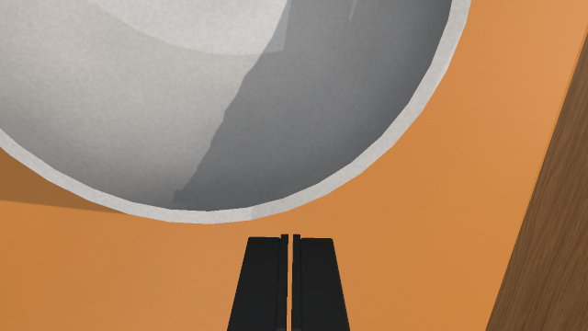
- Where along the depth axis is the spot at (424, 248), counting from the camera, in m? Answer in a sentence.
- The z-distance from the camera to the spot at (424, 248) is 0.13 m.
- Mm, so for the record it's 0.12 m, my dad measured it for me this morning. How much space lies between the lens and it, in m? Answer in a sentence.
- Measured from the camera, the spot at (424, 248) is 0.12 m away.
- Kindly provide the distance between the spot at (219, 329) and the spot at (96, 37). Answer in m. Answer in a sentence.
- Measured in 3D, the distance from the spot at (219, 329) to the spot at (96, 37) is 0.08 m.
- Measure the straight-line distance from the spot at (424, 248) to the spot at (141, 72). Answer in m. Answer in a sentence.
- The Euclidean distance from the spot at (424, 248) to the spot at (141, 72) measures 0.08 m.
